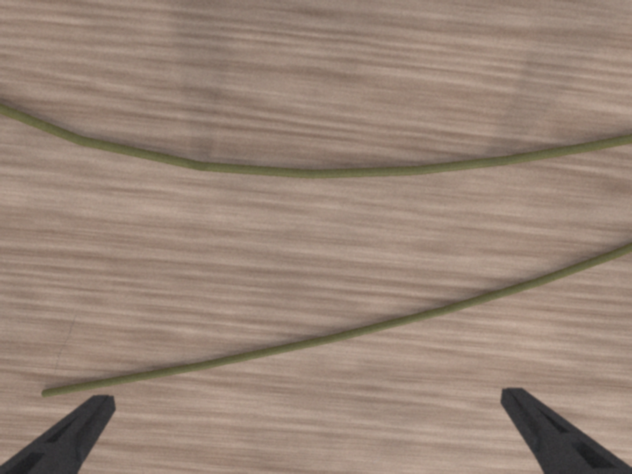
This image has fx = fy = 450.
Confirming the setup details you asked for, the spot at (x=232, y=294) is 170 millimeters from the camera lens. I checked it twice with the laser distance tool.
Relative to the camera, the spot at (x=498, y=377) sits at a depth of 184 millimeters.
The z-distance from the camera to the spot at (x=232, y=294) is 170 millimeters.
